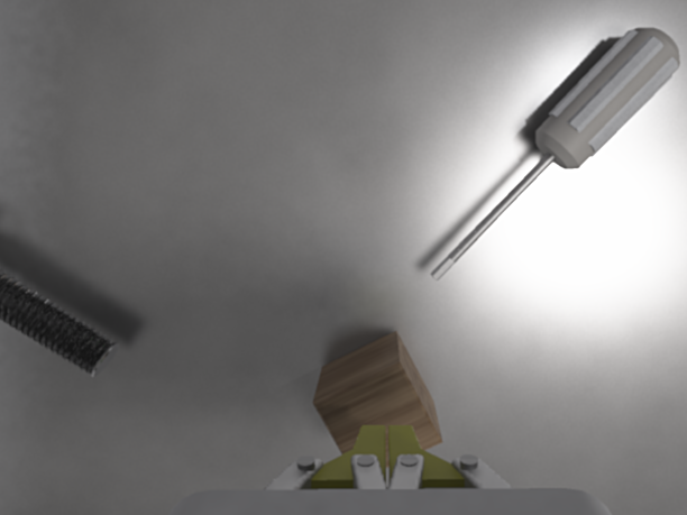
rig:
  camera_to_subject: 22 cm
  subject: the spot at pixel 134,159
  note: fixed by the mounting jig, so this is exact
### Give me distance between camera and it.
22 cm

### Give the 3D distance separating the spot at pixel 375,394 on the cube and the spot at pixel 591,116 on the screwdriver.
12.5 cm

